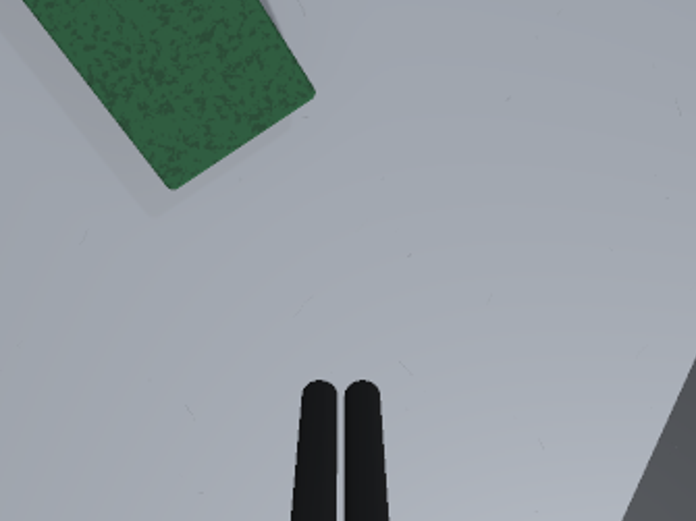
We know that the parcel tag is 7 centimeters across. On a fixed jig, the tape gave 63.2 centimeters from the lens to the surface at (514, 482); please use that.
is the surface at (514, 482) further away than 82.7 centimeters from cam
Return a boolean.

false

